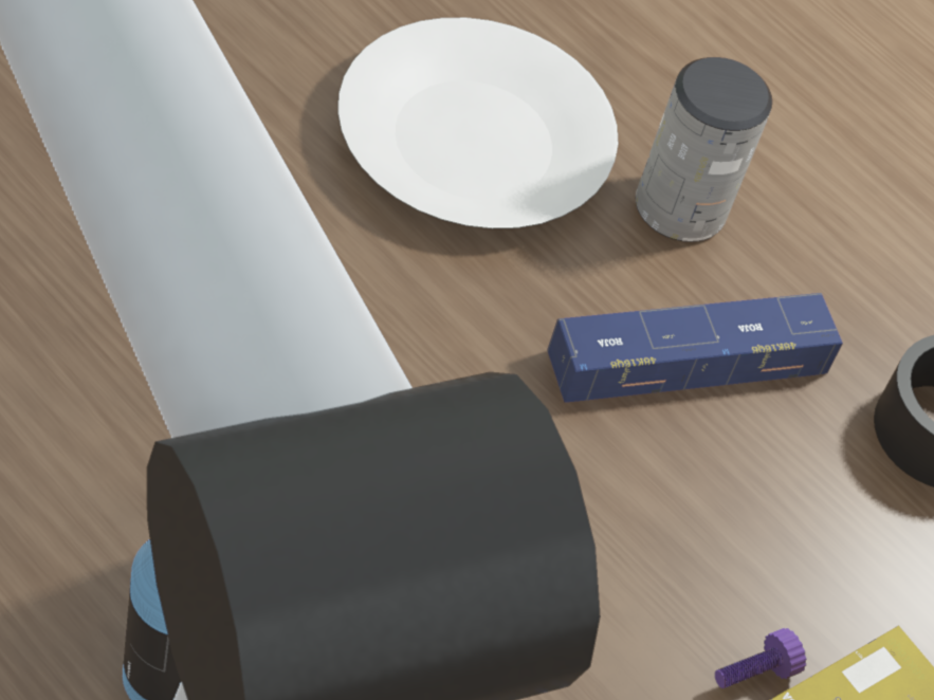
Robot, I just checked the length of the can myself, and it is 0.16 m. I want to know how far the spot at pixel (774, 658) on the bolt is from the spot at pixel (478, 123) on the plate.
The segment joining the spot at pixel (774, 658) on the bolt and the spot at pixel (478, 123) on the plate has a length of 0.56 m.
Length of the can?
The span of the can along its longest direction is 0.16 m.
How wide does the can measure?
The can has a width of 0.08 m.
